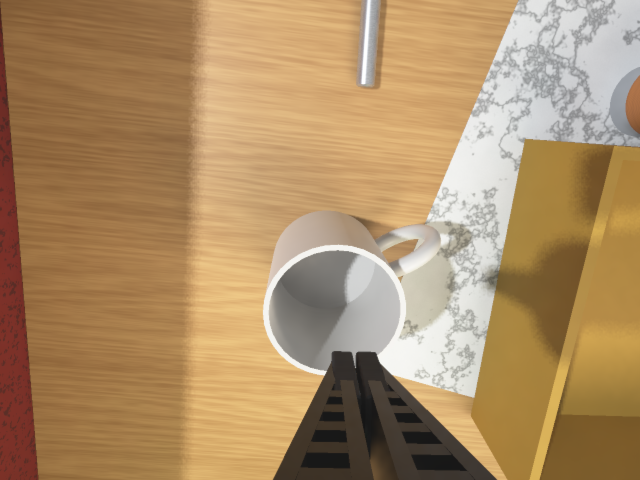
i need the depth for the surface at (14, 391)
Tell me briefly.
I'd estimate 31.7 cm.
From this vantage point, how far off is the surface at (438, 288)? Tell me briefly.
Approximately 32.7 cm.
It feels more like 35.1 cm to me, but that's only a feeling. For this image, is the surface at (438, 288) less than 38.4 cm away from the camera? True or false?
True.
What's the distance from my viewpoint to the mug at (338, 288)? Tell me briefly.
It's about 32 cm away.
